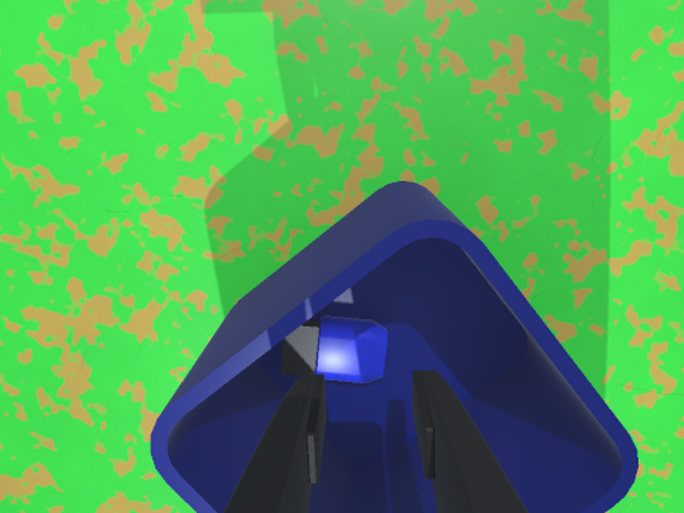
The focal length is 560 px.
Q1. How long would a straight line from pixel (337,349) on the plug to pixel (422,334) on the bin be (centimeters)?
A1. 3.7 cm

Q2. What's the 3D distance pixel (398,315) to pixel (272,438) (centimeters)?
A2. 12.5 cm

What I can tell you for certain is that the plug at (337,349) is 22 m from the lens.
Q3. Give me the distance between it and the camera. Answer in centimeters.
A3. I think there's been a mix-up: it looks like 21.7 cm, not 22 m.

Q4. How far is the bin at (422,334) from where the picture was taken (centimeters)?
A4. 22.9 cm

